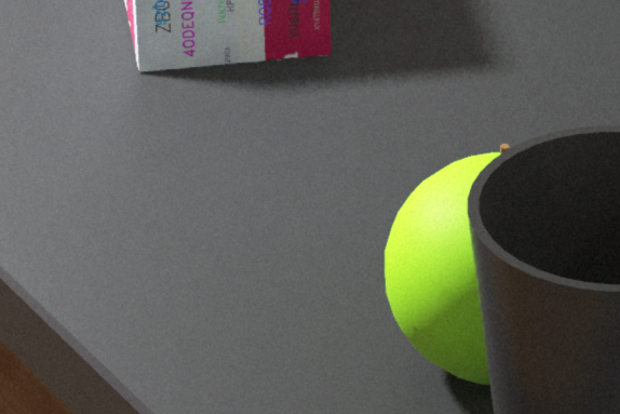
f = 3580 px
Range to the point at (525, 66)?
1165 mm.
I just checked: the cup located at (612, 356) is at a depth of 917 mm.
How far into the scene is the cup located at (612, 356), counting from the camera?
917 mm.
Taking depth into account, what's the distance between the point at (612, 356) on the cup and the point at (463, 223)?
104 mm.
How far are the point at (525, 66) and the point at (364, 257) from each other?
124 mm.
